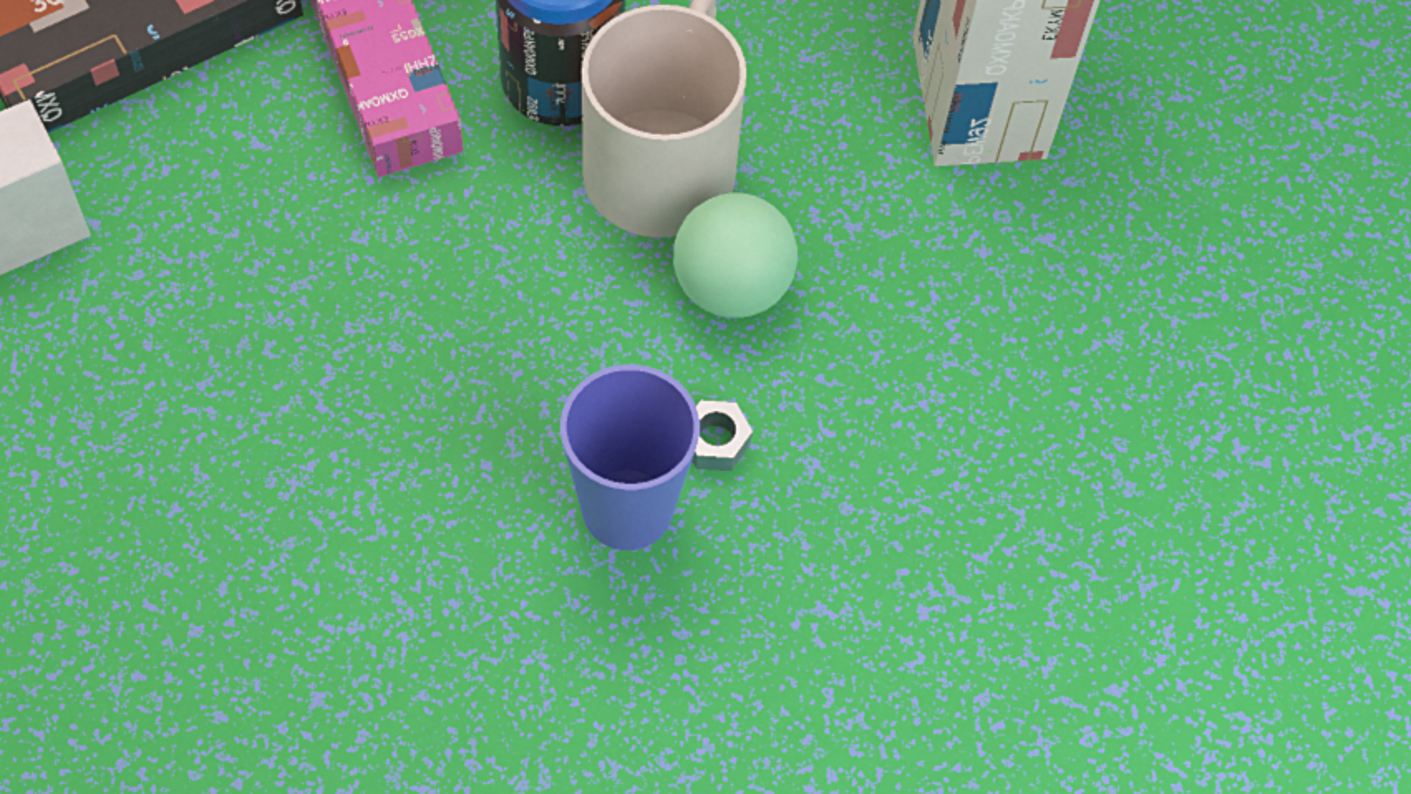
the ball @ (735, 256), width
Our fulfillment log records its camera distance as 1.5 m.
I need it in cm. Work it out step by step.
Depth = 150.0 cm (from the question)
Edge pixels: (673, 256), (796, 256)
Apparent size = 796 - 673 = 123 px
Focal length: about 2160 px
Real size = depth * apparent size / focal length = 150.0 * 123 / 2160 = 8.5 cm
